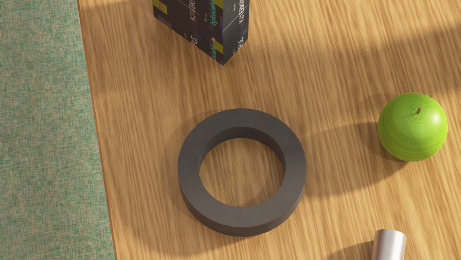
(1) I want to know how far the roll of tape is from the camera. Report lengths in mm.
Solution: 897
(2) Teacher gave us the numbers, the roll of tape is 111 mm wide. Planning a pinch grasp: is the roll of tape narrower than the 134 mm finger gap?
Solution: Yes
